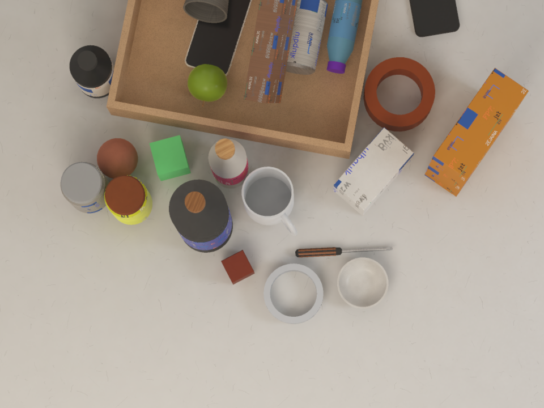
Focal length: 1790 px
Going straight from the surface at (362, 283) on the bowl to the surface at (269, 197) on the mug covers 0.21 metres.
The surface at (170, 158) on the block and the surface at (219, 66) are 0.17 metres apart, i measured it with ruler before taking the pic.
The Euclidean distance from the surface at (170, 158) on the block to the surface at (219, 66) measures 0.17 metres.
